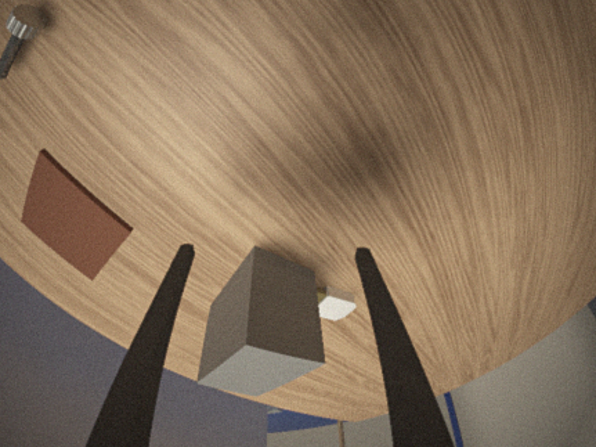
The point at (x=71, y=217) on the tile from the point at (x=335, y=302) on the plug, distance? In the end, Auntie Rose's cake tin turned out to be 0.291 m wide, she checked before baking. 0.199 m
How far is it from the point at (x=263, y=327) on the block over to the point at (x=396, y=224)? 0.101 m
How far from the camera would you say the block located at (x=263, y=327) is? 0.121 m
